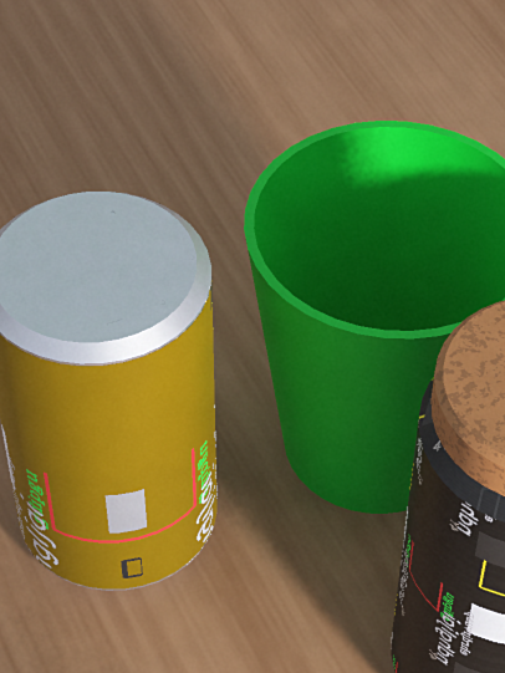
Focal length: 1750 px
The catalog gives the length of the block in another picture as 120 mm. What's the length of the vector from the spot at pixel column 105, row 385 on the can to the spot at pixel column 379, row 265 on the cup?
142 mm.
